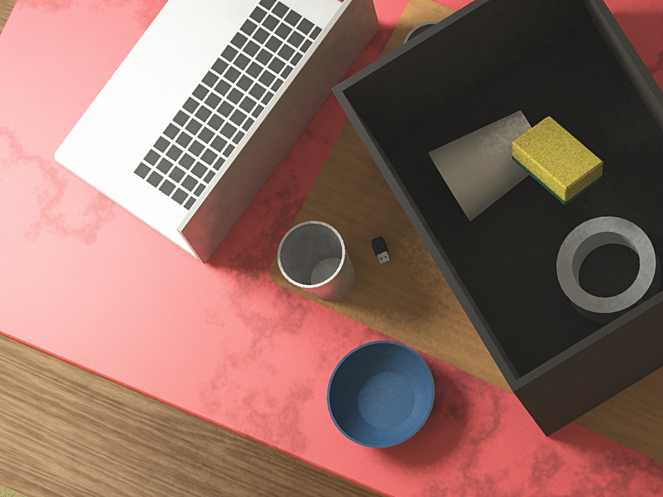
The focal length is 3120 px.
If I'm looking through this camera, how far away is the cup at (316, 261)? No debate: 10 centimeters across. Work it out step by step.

Actual size = 10.0 cm (given)
Edges: (282, 238), (355, 279)
Size in pixels = √((355 − 282)² + (279 − 238)²) = 84 px
Distance = focal length × actual size ÷ size in pixels = 3120 × 10.0 ÷ 84 = 371.4 cm
